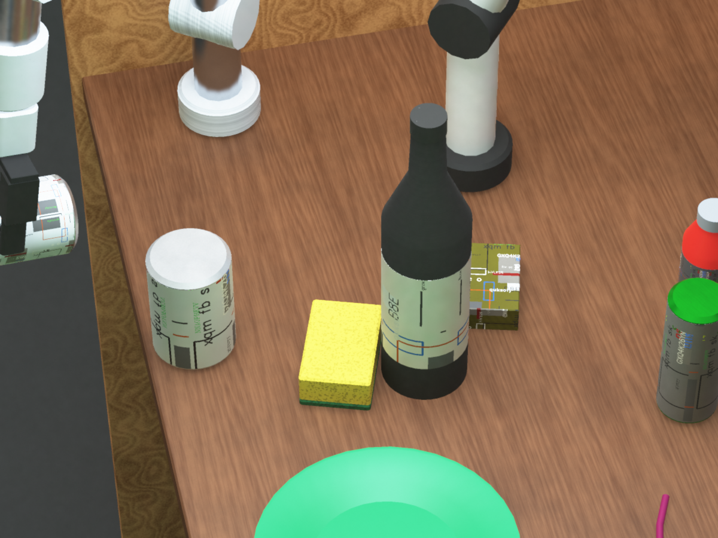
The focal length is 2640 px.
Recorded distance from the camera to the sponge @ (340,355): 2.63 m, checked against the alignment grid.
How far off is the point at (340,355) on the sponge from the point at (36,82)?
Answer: 0.47 m
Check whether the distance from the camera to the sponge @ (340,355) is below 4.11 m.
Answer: yes
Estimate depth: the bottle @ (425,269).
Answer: 2.51 m
